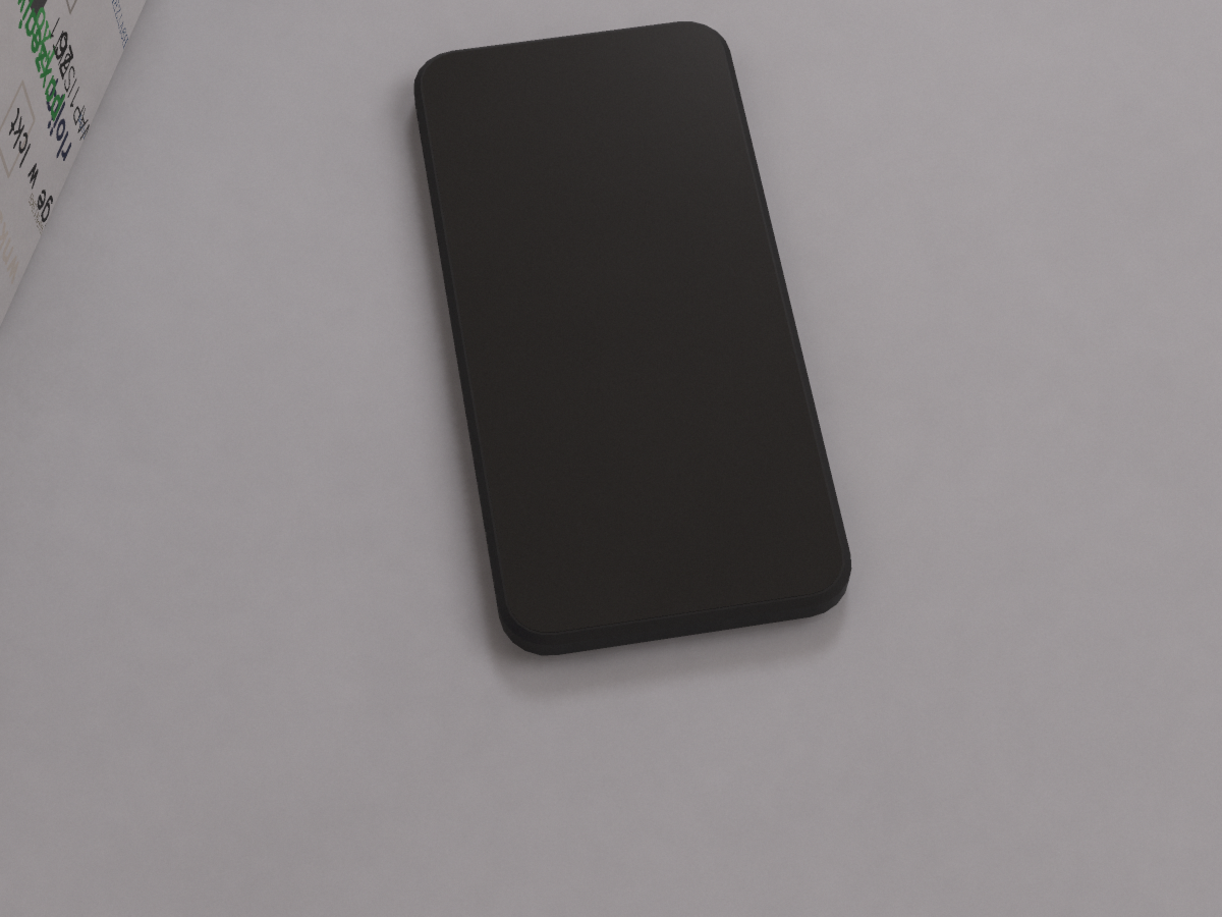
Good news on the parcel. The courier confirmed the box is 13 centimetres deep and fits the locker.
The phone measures 7.2 centimetres across.
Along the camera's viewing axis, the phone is 54.1 centimetres out.
